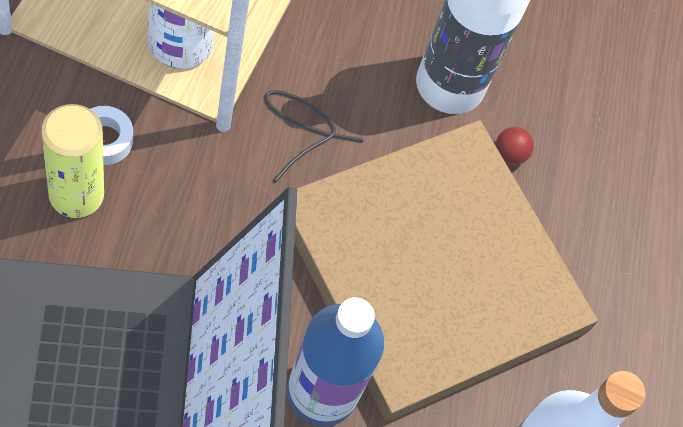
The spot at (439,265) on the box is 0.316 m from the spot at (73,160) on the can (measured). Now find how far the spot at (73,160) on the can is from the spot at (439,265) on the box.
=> 0.316 m
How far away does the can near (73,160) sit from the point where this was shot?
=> 1.001 m
